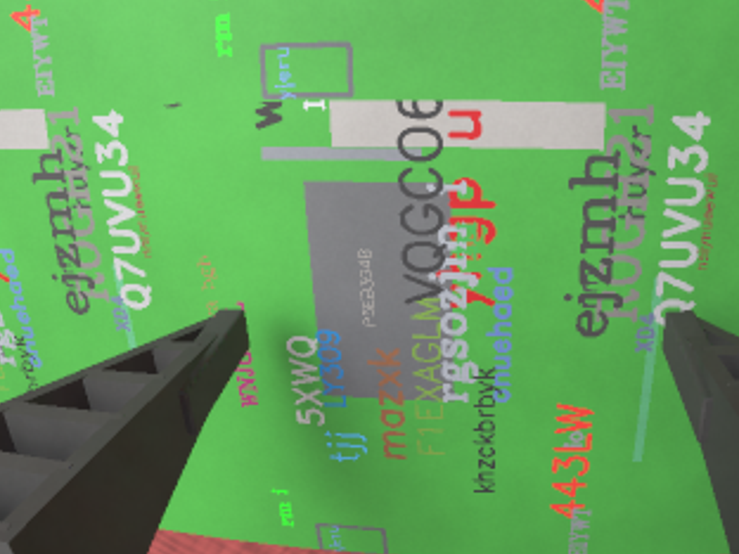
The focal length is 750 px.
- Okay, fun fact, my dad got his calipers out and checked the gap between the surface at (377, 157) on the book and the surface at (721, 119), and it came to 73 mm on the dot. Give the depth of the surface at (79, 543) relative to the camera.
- About 96 mm
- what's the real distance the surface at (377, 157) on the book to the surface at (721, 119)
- 73 mm
